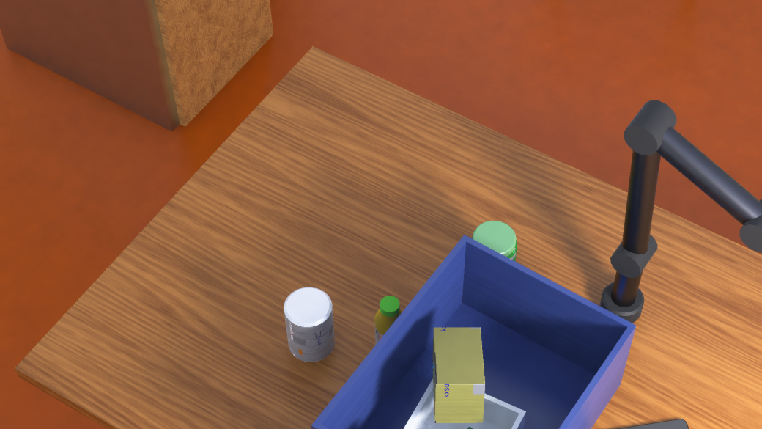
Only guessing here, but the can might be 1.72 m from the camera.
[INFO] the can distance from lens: 2.02 m
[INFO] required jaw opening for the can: 0.07 m
